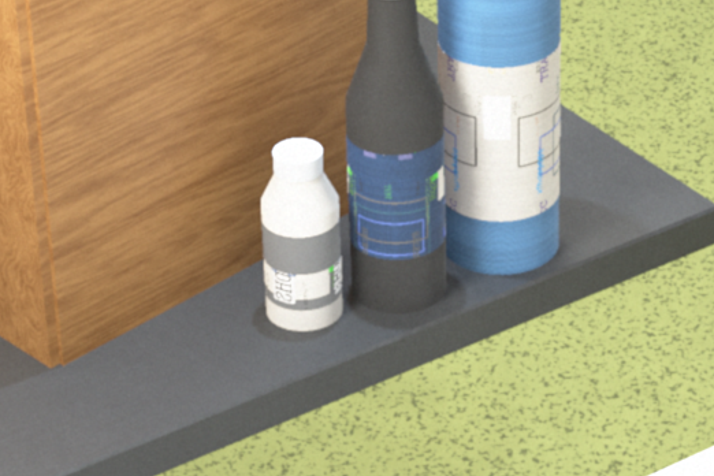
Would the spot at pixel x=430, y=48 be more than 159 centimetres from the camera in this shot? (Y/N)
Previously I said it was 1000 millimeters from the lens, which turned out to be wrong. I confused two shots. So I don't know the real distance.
Y
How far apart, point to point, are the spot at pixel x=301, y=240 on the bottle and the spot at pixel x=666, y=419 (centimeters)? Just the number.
115
